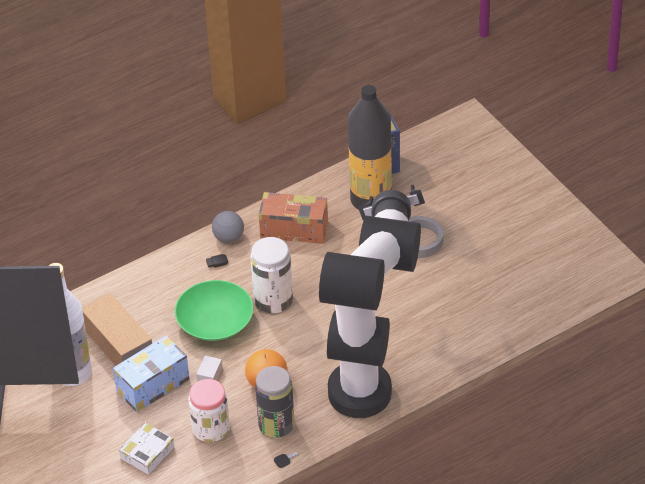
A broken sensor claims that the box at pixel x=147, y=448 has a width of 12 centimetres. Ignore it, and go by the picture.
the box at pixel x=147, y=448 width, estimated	9 centimetres
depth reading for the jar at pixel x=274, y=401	426 centimetres
